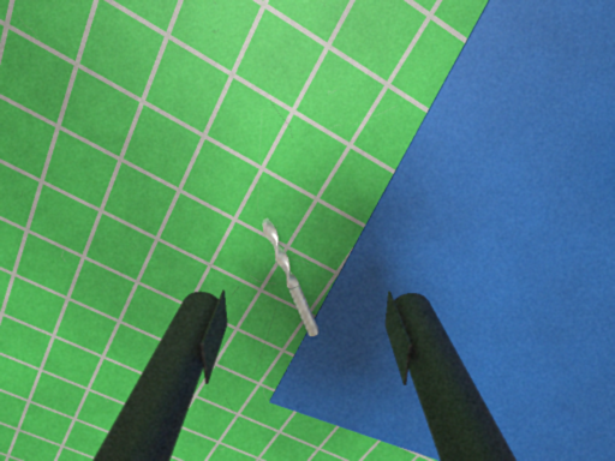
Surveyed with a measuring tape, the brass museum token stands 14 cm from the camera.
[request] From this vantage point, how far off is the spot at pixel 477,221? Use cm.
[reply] 19.9 cm
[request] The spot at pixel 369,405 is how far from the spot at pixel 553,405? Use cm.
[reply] 12.2 cm
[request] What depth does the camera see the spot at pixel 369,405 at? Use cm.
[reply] 25.2 cm
